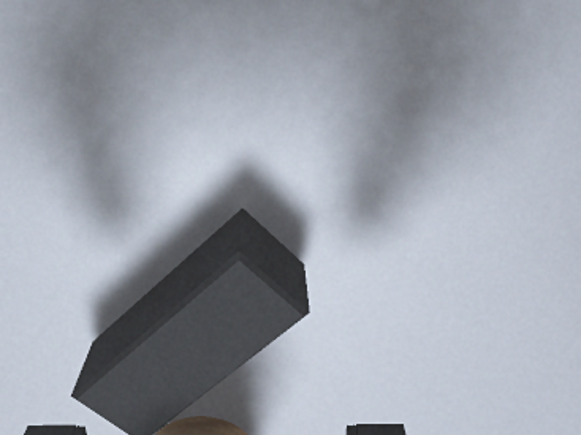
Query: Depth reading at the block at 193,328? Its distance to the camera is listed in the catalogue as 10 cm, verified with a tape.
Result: 10 cm
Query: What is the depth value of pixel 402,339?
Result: 12.5 cm
